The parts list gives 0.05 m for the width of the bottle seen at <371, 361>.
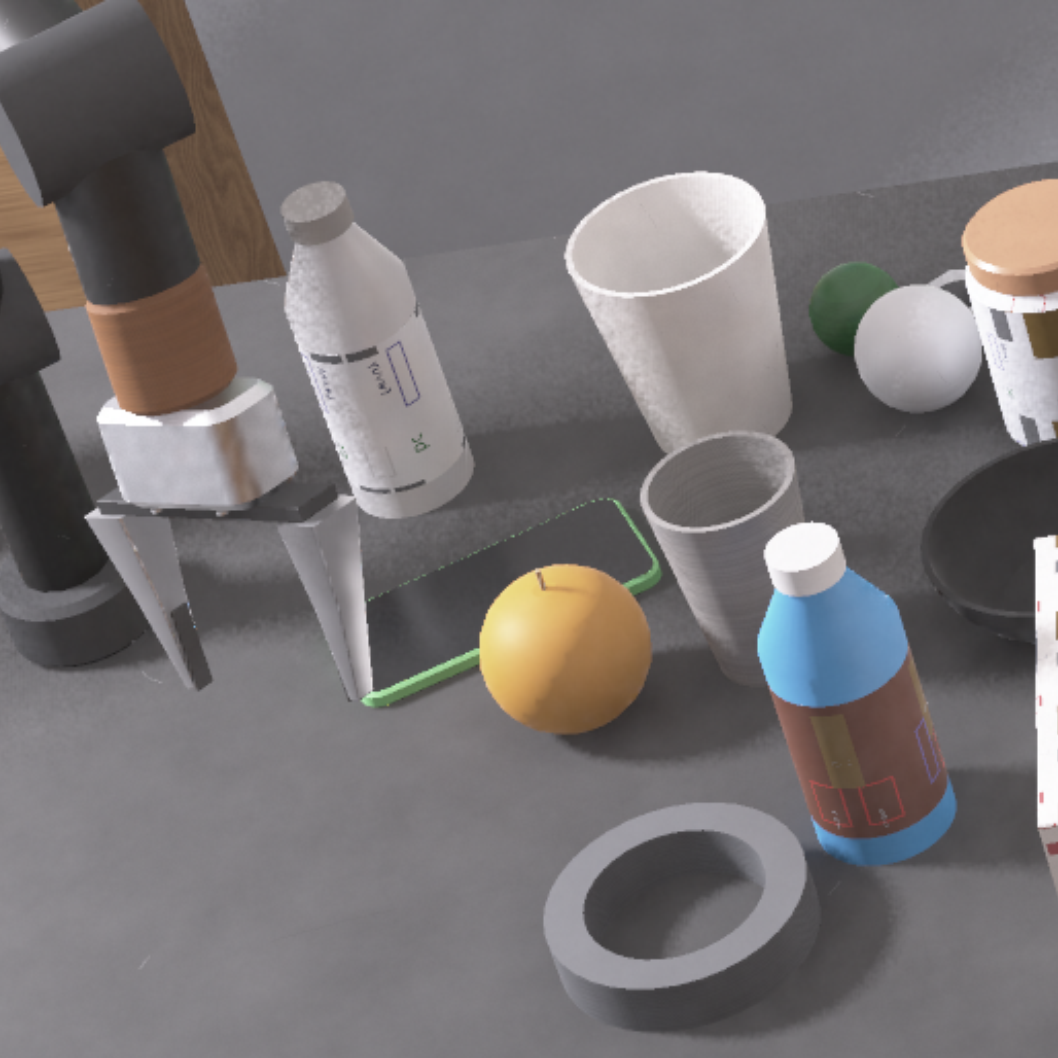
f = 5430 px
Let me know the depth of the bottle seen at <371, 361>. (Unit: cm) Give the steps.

True size ≈ 5.0 cm (your figure)
Endpoints: (307, 371), (424, 326)
Apparent size = √((424 − 307)² + (371 − 326)²) = 125 px
Depth = focal length × true size ÷ apparent size = 5430 × 5.0 ÷ 125 = 217.2 cm
